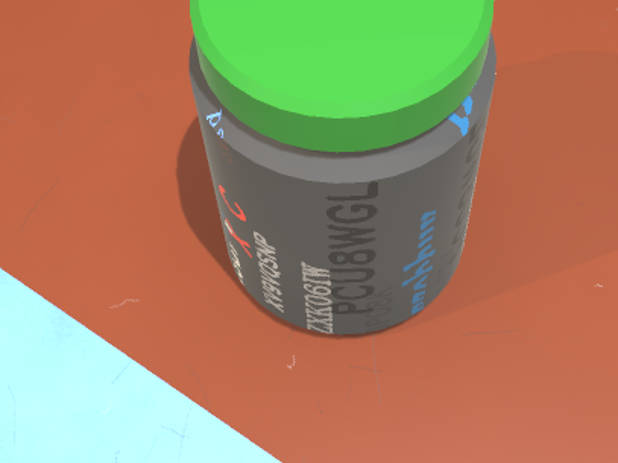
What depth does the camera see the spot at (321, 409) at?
25.9 cm

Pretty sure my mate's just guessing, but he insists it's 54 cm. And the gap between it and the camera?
25.9 cm

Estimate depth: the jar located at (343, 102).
18.4 cm

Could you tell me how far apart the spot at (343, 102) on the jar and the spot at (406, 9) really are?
2.5 cm

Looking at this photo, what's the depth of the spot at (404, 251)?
22.9 cm

